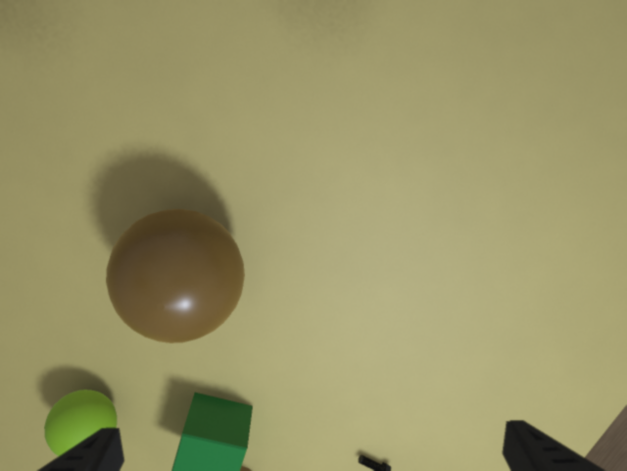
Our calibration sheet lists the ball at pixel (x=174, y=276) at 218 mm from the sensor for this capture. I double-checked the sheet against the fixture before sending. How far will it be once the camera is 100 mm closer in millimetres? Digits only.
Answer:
118
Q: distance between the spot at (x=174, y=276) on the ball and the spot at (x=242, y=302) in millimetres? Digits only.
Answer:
82
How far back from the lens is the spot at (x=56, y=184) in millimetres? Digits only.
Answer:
267
